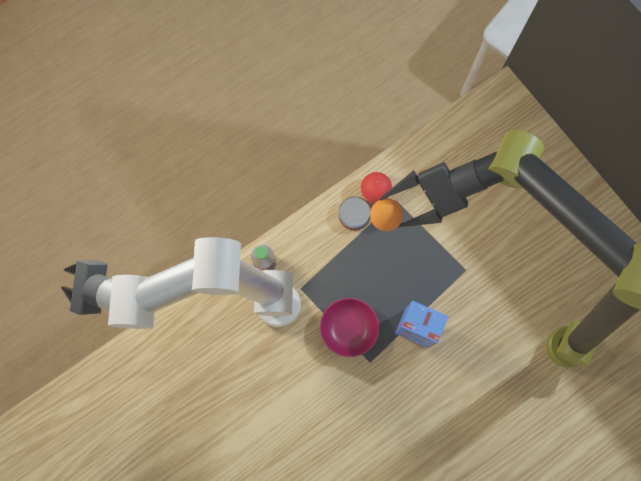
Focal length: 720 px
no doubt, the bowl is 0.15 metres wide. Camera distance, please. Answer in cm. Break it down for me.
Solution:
Real size ≈ 15.0 cm (your figure)
Edge pixels: (320, 327), (378, 327)
Apparent size = 378 - 320 = 58 px
Distance = focal length · real size / apparent size = 720 · 15.0 / 58 = 186.2 cm
